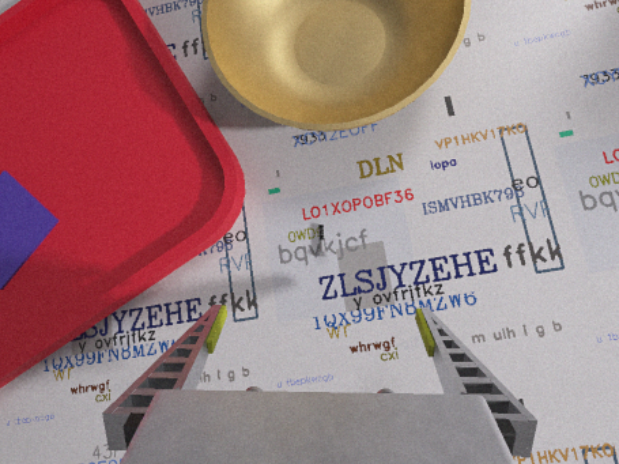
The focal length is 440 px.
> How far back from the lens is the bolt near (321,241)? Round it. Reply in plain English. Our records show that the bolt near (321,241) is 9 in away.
The bolt near (321,241) is at a depth of 9 in.
